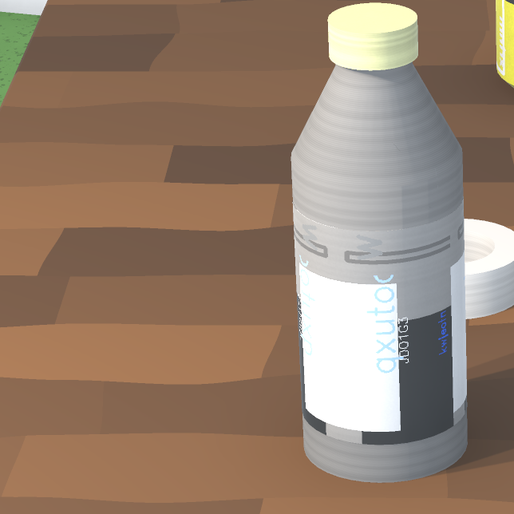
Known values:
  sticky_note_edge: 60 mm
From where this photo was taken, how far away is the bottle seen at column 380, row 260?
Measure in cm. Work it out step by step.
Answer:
Real size ≈ 16.7 cm
Edges: (373, 3), (383, 482)
Size in pixels = sqrt((383 - 373)^2 + (482 - 3)^2) = 479 px
Focal length ≈ 2920 px
Depth = focal length * real size / size in pixels = 2920 * 16.7 / 479 = 101.8 cm
